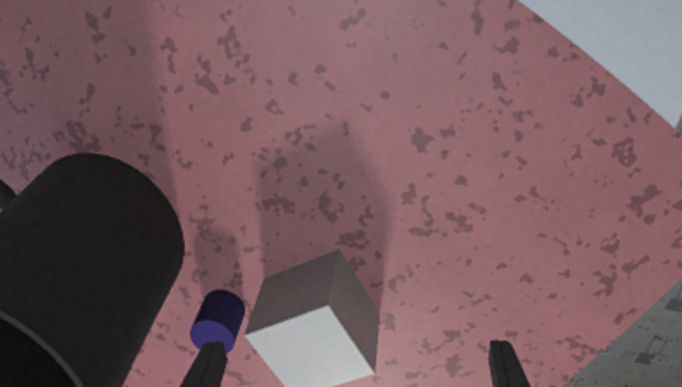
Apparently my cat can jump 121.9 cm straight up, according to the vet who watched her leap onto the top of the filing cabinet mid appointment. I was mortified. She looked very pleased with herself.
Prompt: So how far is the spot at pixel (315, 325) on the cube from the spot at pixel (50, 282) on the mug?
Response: About 10.5 cm, straight-line.

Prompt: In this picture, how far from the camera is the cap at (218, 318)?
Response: Roughly 27.5 cm from the viewpoint.

